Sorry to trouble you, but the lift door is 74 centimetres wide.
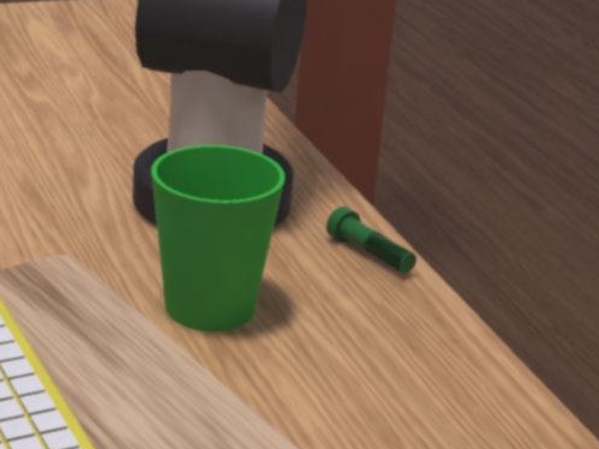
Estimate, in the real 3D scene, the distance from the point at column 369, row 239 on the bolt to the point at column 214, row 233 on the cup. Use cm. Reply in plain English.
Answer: They're about 17.3 centimetres apart.
